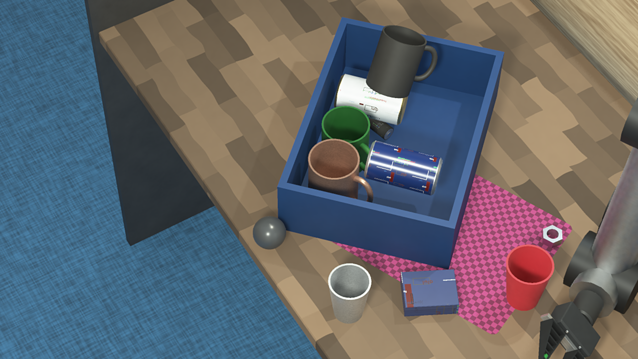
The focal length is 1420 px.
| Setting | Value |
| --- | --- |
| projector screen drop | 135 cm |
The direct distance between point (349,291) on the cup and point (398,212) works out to 16 cm.
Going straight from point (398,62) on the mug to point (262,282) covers 94 cm.
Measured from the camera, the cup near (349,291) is 233 cm away.
